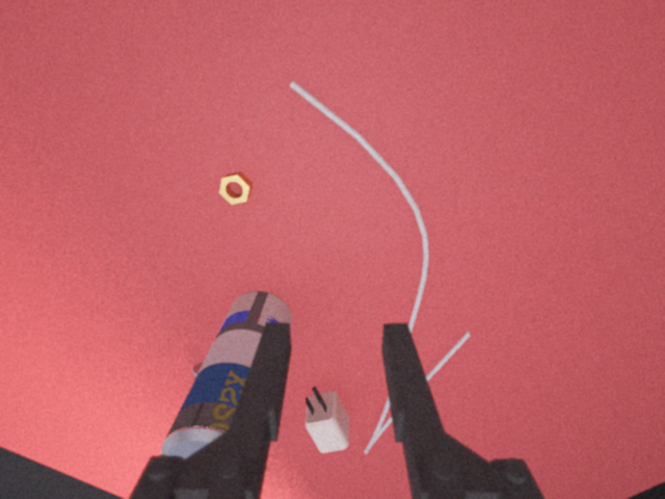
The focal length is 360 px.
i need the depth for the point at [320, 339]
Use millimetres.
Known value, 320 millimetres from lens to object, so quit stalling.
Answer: 320 millimetres
